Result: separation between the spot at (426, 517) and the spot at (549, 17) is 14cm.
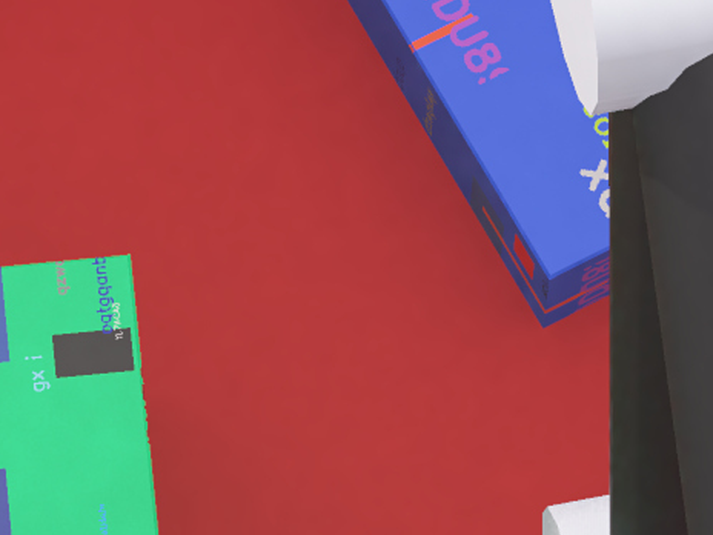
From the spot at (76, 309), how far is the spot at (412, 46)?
15cm.
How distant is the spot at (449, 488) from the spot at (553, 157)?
9cm.
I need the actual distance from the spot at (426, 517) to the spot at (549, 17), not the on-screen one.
14cm.
